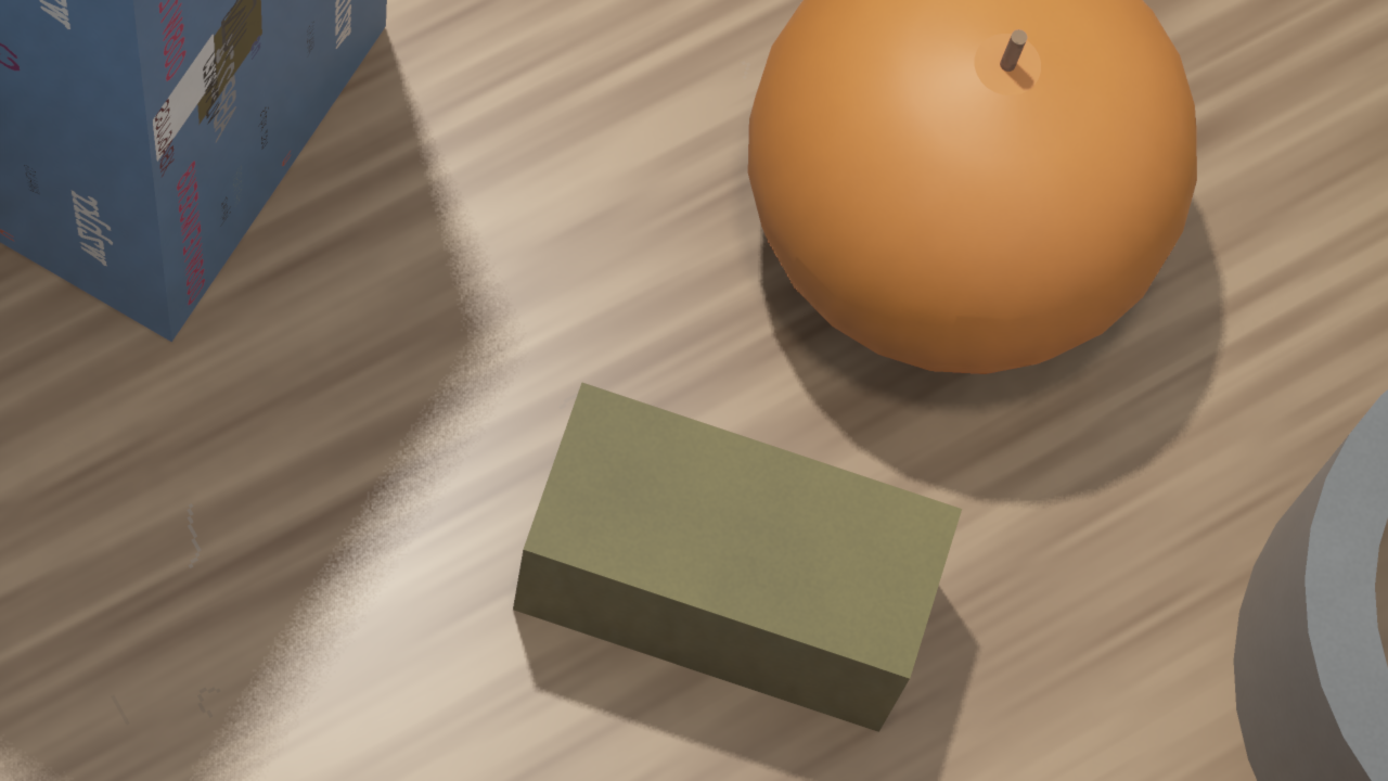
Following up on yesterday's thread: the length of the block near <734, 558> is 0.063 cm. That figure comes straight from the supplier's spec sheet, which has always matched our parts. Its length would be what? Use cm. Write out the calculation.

0.063 cm can't be right, so I'll go by the picture.
Distance ≈ 58.1 cm
Opposite edges: (542, 494), (926, 622)
Apparent span = √((926 − 542)² + (622 − 494)²) = 405 px
Focal length ≈ 3720 px
True span = distance × apparent span / focal length = 58.1 × 405 / 3720 = 6.3 cm
